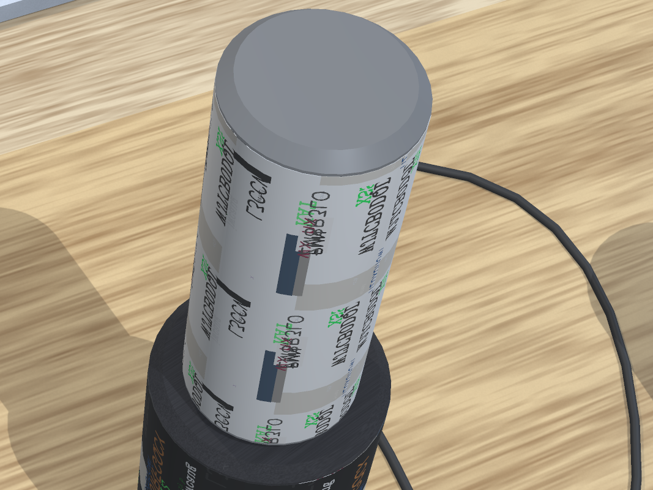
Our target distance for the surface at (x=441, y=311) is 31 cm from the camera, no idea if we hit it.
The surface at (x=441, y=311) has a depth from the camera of 73 cm.
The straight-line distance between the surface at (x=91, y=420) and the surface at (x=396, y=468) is 12 cm.
